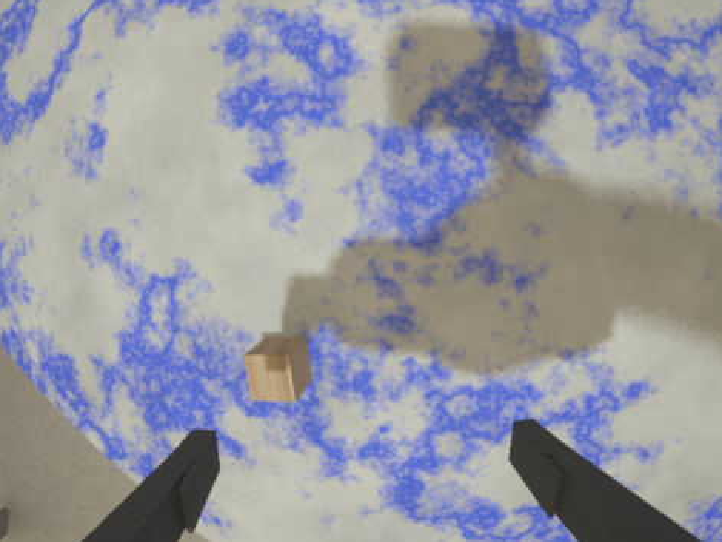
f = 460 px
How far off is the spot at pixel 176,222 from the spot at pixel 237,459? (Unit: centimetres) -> roughly 15.7 cm
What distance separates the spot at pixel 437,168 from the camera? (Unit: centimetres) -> roughly 22.4 cm
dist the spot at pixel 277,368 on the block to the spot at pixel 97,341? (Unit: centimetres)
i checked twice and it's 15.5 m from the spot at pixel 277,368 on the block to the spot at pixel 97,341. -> Roughly 15.5 cm. The 15.5 m figure must have the wrong number or unit.
